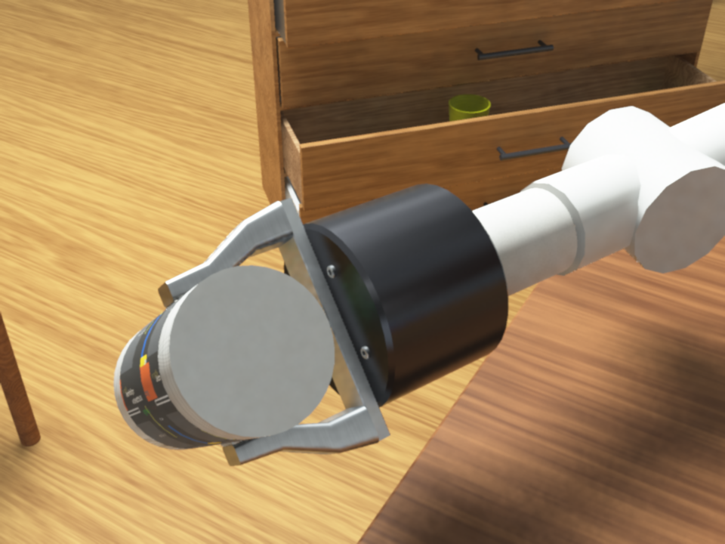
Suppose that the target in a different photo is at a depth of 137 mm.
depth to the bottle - 262 mm
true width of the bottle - 50 mm
